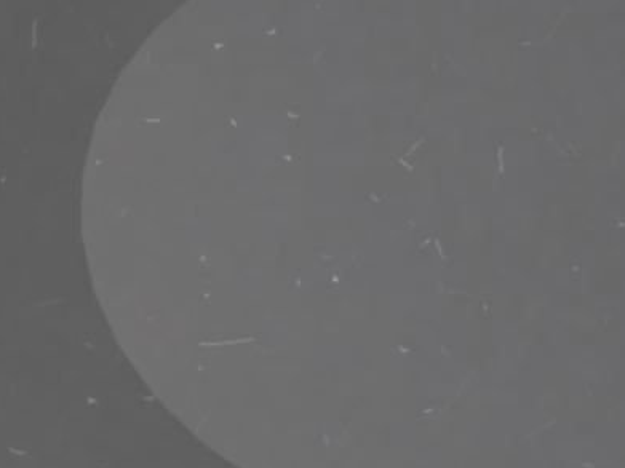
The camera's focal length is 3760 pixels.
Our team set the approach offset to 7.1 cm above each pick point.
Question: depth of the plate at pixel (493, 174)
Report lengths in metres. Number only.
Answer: 0.518

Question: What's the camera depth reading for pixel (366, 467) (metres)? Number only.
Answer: 0.486

